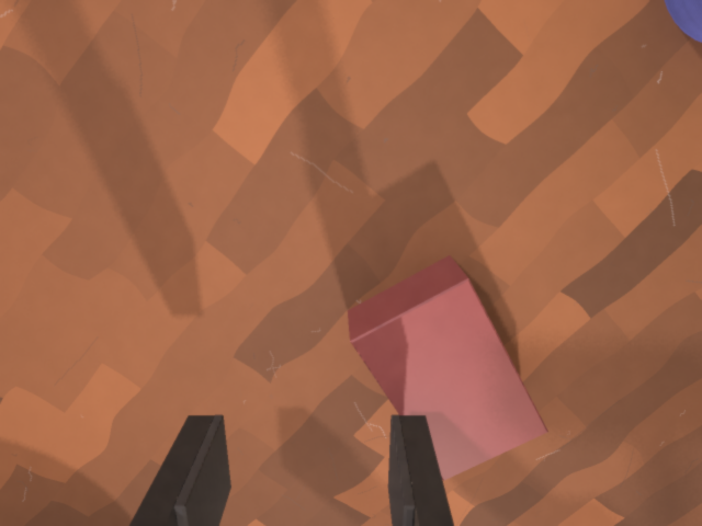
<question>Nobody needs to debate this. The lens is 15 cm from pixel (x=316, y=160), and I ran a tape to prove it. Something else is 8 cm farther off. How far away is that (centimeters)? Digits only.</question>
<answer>23</answer>
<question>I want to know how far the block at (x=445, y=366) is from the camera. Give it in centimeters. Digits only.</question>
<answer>15.2</answer>
